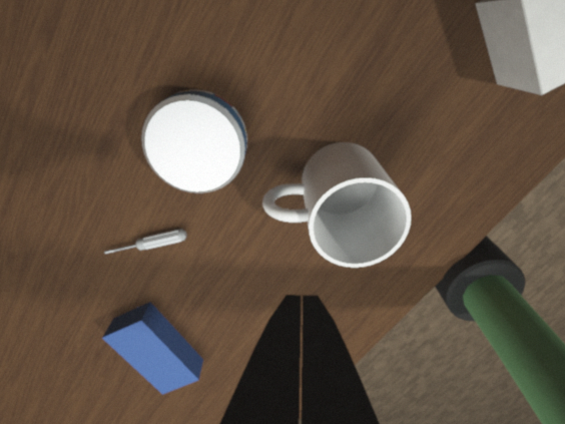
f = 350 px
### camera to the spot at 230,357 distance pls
The camera is separated from the spot at 230,357 by 18 in.

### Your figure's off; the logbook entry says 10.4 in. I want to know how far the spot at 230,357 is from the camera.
Measured from the camera, the spot at 230,357 is 10.4 in away.

